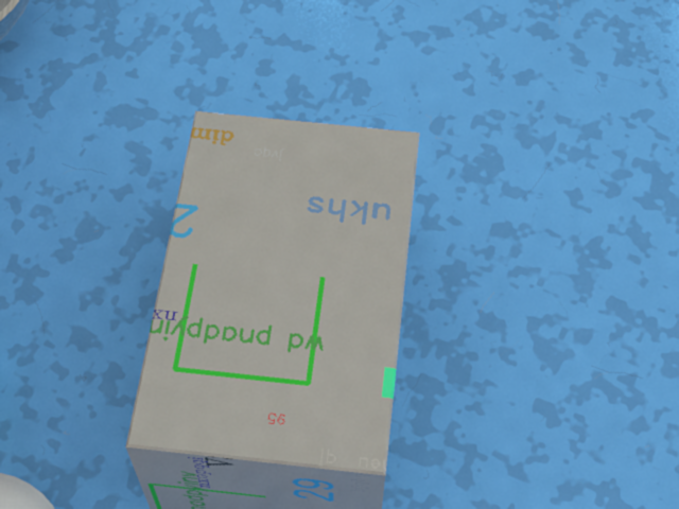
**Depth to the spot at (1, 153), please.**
Around 519 millimetres

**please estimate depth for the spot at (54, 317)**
Around 482 millimetres

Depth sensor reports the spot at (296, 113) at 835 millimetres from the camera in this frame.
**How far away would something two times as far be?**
1670 millimetres

